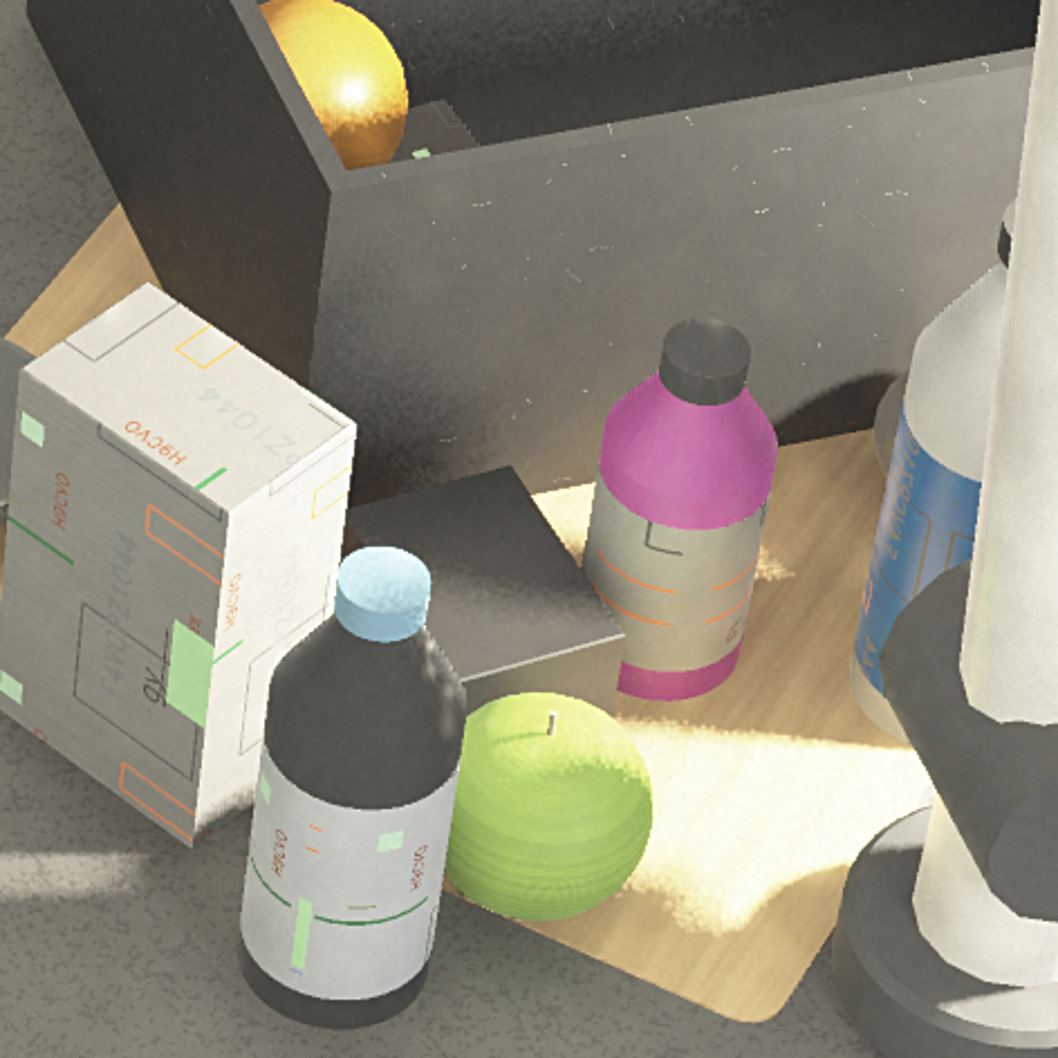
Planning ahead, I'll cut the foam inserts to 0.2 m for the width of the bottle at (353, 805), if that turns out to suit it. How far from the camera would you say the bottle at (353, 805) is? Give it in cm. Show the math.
Actual size ≈ 6.4 cm
Opposite edges: (259, 775), (453, 800)
Size in the image = sqrt((453 - 259)^2 + (800 - 775)^2) = 196 px
Focal length ≈ 6780 px
Distance from the camera = focal length * actual size / size in the image = 6780 * 6.4 / 196 = 221.4 cm
